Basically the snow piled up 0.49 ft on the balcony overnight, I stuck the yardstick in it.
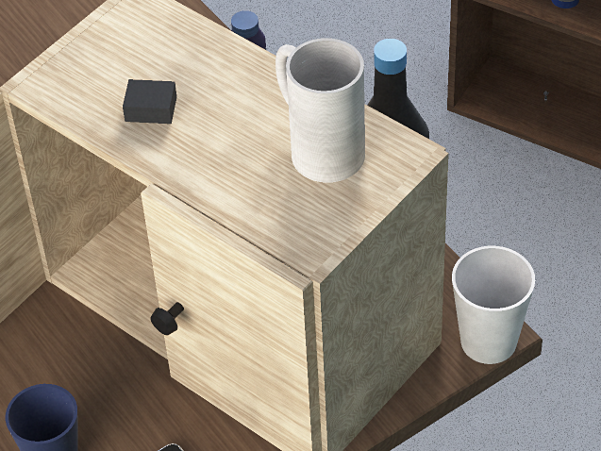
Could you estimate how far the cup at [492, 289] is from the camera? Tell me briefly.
Its depth is about 6 ft.

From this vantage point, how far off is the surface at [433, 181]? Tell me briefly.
I'd estimate 5 ft.

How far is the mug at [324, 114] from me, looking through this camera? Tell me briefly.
About 5 ft.

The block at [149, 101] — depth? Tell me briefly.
Approximately 5 ft.

